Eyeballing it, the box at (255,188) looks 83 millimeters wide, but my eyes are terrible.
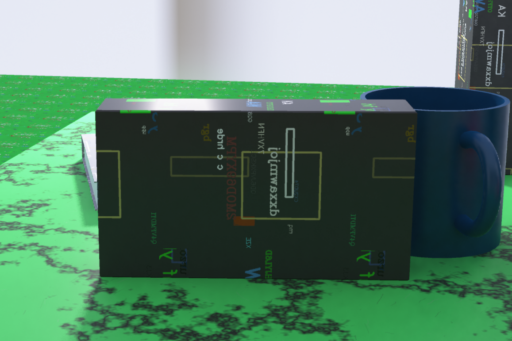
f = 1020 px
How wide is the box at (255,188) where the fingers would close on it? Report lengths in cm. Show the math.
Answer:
Depth ≈ 56.8 cm
Endpoints: (255, 278), (256, 99)
Apparent size = √((256 - 255)² + (278 - 99)²) = 179 px
Real size = depth × apparent size / focal length = 56.8 × 179 / 1020 = 10.0 cm
